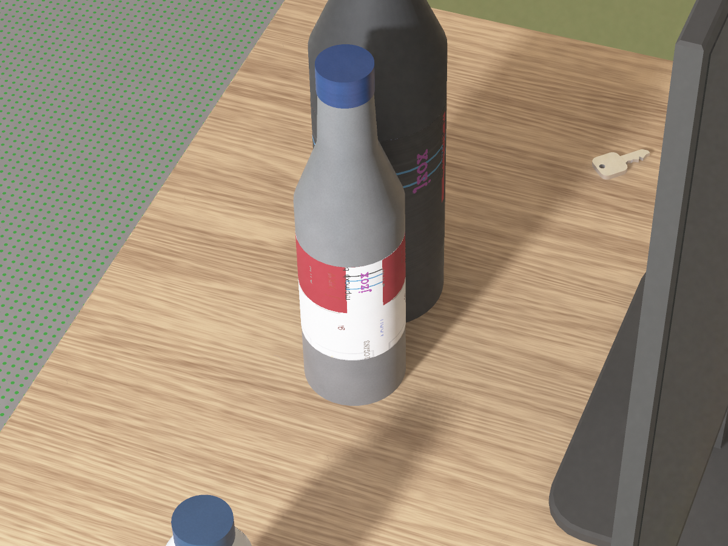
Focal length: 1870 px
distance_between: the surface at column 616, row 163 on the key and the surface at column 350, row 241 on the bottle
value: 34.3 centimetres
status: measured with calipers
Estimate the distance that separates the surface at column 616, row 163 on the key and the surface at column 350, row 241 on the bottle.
From what you told me, 34.3 centimetres.
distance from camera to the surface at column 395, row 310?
122.4 centimetres from the camera.
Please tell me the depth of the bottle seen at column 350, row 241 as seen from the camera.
The depth is 115.9 centimetres.
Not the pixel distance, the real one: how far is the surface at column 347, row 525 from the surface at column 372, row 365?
It comes to 11 centimetres.
